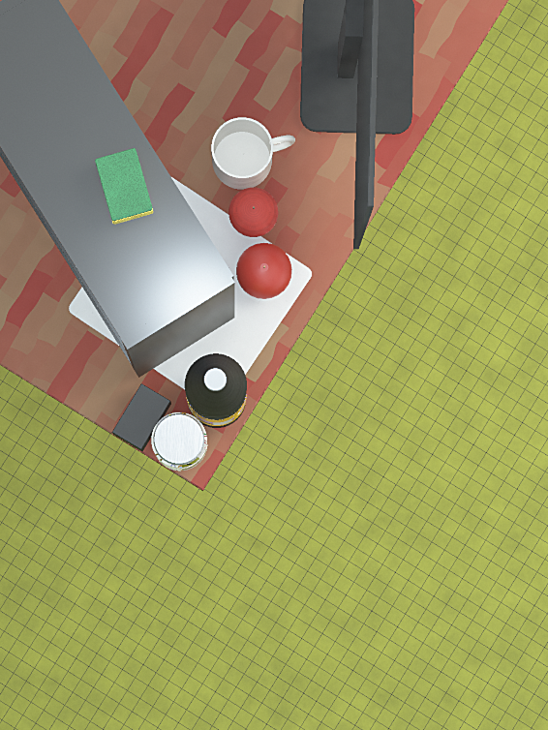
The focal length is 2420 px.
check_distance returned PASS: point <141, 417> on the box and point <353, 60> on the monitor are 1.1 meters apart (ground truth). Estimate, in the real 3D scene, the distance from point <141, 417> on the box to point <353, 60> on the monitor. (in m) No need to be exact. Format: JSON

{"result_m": 1.1}

